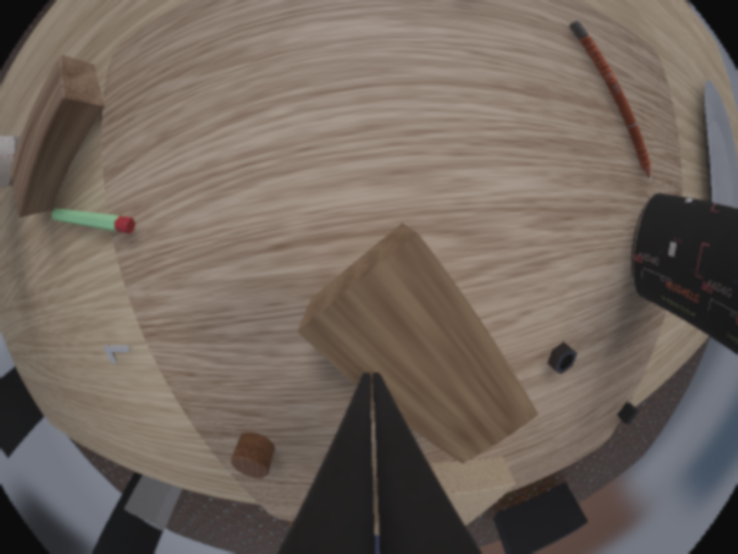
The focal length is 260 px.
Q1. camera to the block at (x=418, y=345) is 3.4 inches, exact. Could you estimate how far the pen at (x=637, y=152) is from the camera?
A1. roughly 3.4 inches

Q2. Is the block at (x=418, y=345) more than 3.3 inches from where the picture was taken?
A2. yes

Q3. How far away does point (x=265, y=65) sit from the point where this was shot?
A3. roughly 3.1 inches

